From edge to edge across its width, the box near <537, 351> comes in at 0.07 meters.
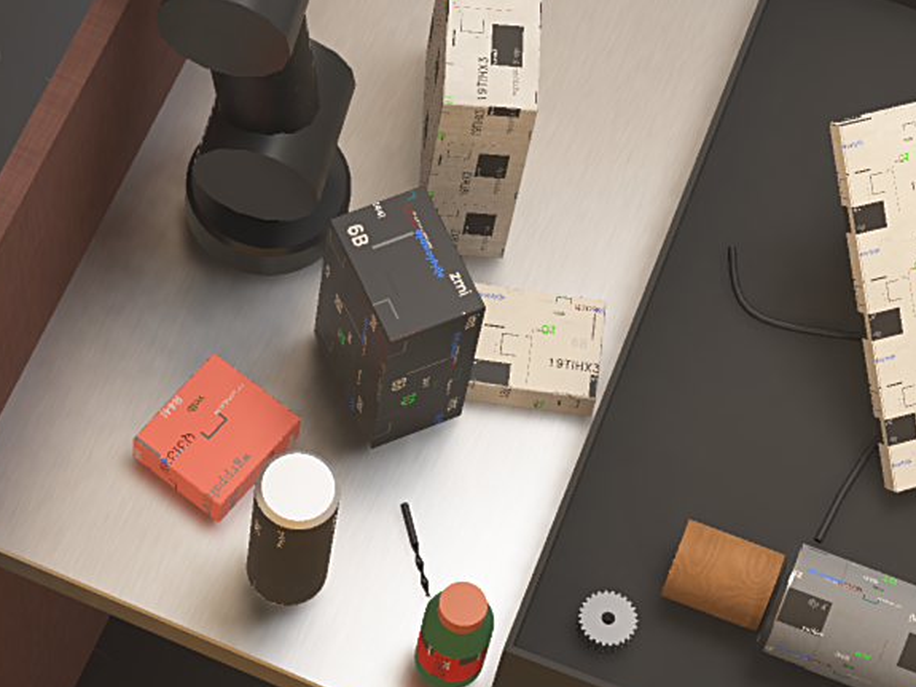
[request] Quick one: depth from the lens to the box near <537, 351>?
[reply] 1.97 meters
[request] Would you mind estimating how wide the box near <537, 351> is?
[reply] 0.07 meters
